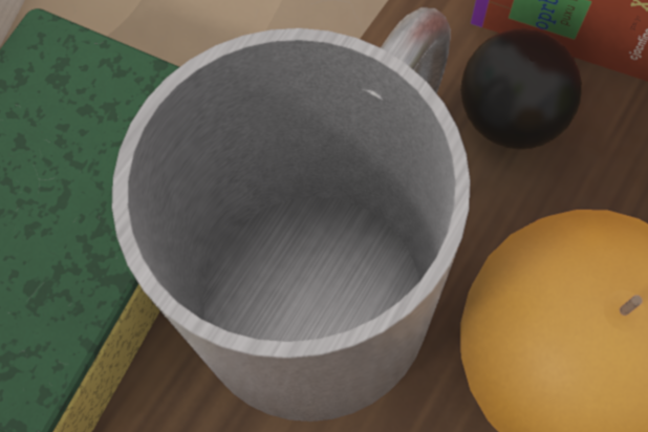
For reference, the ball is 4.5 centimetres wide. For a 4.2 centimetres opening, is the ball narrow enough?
no

